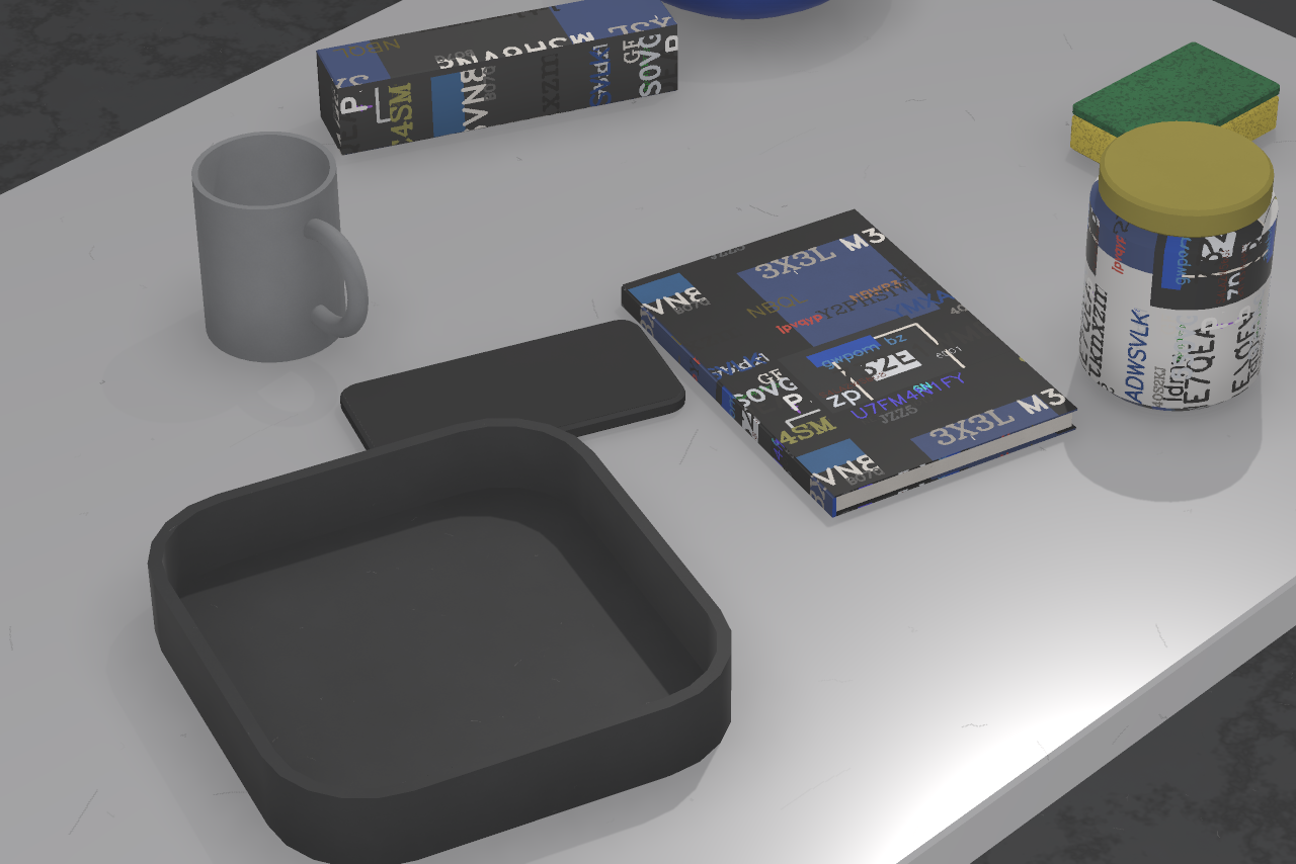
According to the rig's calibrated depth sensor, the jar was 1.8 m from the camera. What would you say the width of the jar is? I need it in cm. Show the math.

Depth ≈ 180.0 cm, as given
Edge pixels: (1086, 259), (1270, 273)
Apparent size = √((1270 − 1086)² + (273 − 259)²) = 185 px
Focal length ≈ 3870 px
Physical size = depth × apparent size / focal length = 180.0 × 185 / 3870 = 8.6 cm
